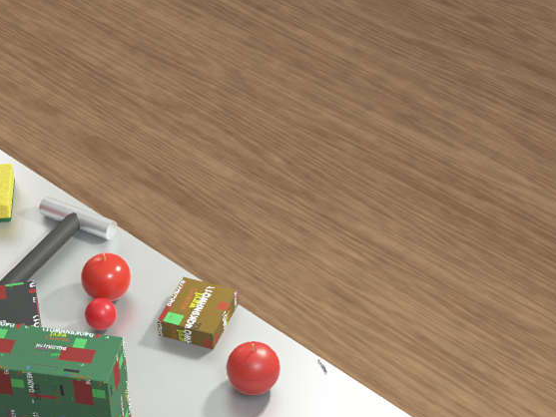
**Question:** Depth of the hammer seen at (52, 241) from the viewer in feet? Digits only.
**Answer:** 6.1

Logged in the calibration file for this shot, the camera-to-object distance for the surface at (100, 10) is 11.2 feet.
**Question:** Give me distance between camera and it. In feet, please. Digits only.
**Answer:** 11.2

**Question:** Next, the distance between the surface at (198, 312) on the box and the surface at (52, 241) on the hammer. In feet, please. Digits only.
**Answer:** 0.7

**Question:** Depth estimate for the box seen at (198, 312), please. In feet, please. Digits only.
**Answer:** 5.3

